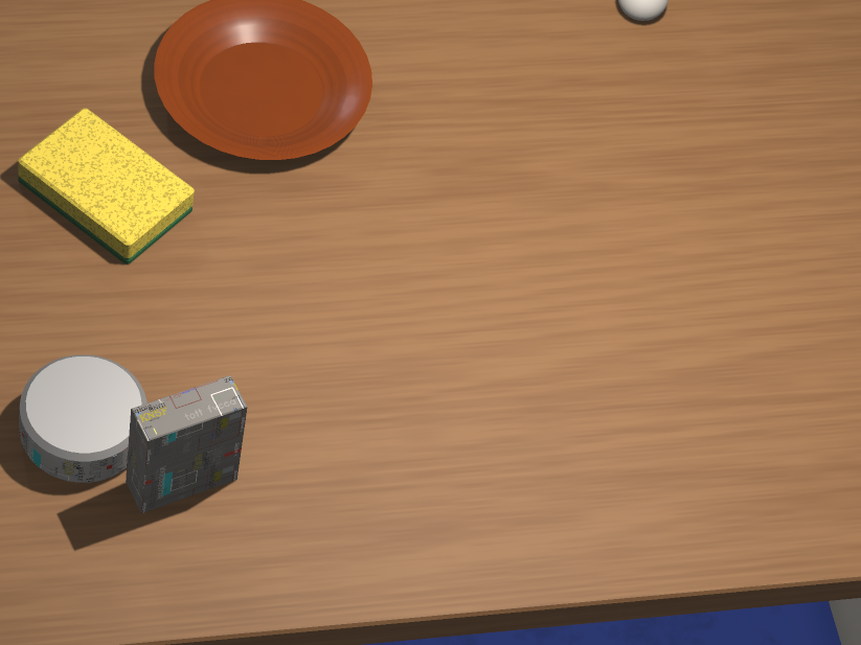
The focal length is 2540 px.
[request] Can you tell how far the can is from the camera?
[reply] 1.69 m.
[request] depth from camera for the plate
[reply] 1.92 m.
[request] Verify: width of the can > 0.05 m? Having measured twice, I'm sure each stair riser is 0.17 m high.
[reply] Yes.
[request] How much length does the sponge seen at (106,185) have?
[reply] 0.11 m.
